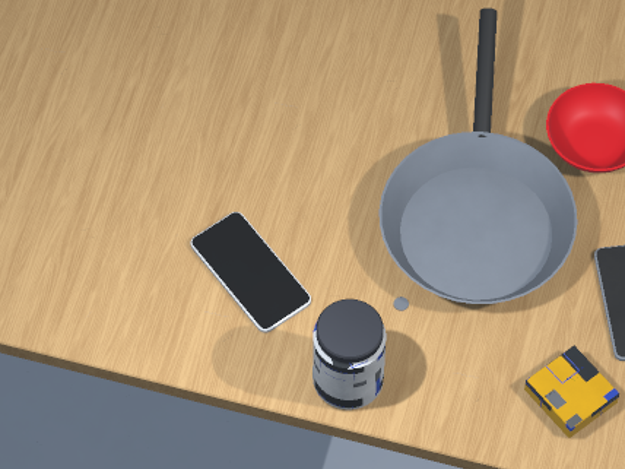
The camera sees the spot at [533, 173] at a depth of 3.29 metres.
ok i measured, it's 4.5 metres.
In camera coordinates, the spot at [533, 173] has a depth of 4.5 metres.
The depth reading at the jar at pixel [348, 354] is 4.16 metres.
